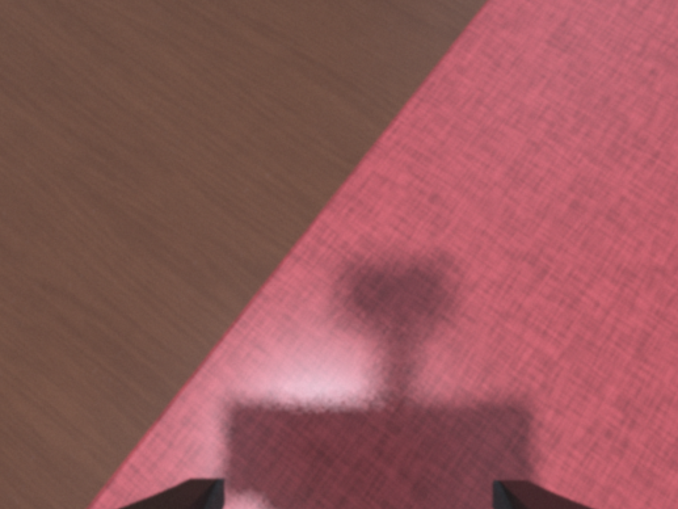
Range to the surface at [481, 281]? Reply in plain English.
Maybe 22 centimeters.
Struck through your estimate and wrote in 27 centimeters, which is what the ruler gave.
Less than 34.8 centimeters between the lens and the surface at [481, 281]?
yes
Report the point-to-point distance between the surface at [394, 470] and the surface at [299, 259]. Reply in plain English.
12.3 centimeters
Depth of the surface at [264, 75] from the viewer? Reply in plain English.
The depth is 136.8 centimeters.
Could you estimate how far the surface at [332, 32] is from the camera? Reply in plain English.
Depth: 139.9 centimeters.
